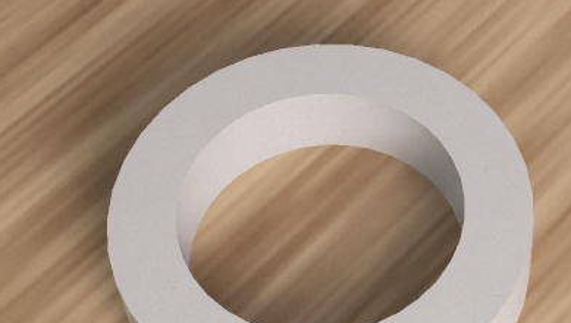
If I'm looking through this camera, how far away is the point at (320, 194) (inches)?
16.6 inches
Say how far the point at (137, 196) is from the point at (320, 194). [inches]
2.1 inches
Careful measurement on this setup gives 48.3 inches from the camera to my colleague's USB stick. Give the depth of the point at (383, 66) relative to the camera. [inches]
16.3 inches
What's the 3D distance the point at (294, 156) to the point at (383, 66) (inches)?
1.5 inches
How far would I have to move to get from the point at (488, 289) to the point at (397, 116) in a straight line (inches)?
2.5 inches
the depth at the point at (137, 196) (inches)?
15.6 inches
